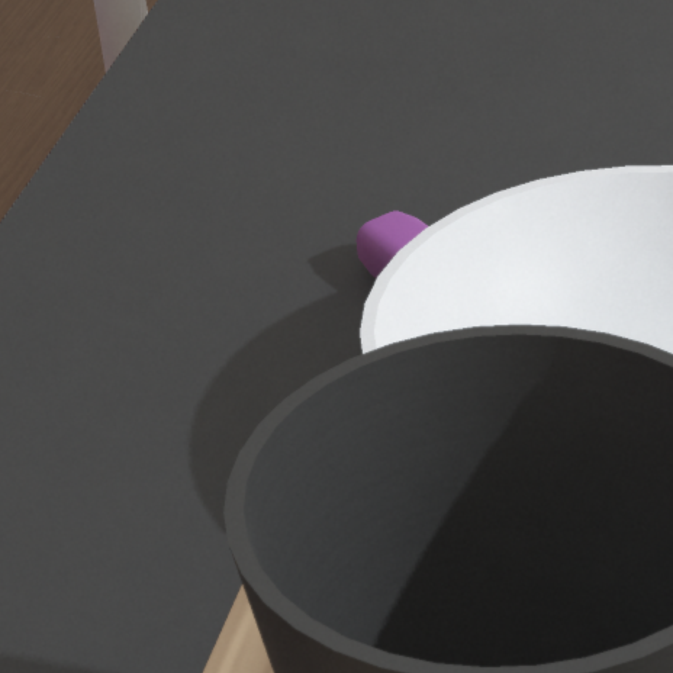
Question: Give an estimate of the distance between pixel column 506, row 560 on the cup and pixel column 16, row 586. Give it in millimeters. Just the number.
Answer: 123

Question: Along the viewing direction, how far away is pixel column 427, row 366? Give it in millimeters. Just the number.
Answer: 362

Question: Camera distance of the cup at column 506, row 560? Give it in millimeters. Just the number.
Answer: 380

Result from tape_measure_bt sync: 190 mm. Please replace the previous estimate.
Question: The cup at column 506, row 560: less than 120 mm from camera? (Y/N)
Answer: N

